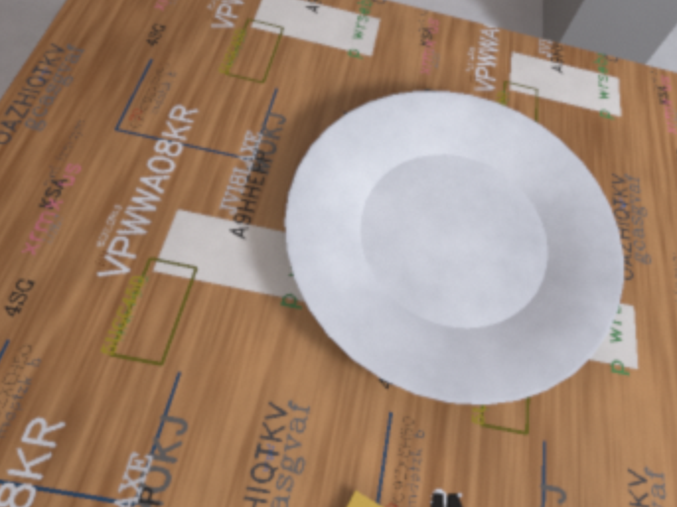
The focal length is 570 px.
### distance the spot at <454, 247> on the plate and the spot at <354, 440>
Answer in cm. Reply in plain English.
The direct distance between the spot at <454, 247> on the plate and the spot at <354, 440> works out to 14.7 centimeters.

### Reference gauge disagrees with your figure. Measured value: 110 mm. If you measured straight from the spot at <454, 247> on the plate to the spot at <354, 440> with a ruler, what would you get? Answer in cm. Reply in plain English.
The spot at <454, 247> on the plate and the spot at <354, 440> are 11 centimeters apart.

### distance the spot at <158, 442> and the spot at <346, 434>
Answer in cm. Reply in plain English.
The 3D distance between the spot at <158, 442> and the spot at <346, 434> comes to 7.9 centimeters.

